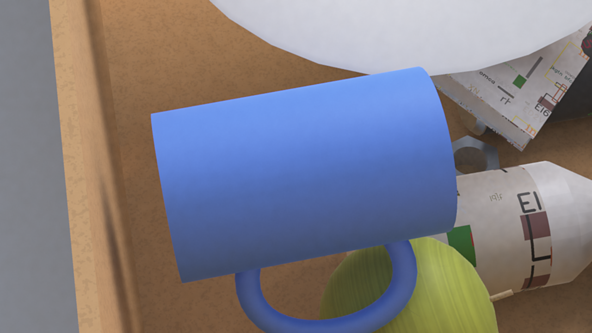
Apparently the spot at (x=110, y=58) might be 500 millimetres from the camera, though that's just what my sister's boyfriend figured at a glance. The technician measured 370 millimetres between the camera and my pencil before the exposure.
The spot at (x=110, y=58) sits 656 millimetres from the camera.
